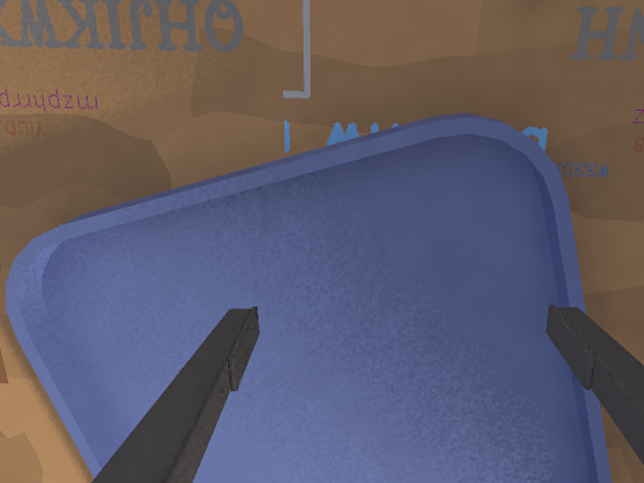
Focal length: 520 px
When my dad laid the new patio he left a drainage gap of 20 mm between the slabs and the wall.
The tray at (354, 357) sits 237 mm from the camera.
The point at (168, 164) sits 221 mm from the camera.
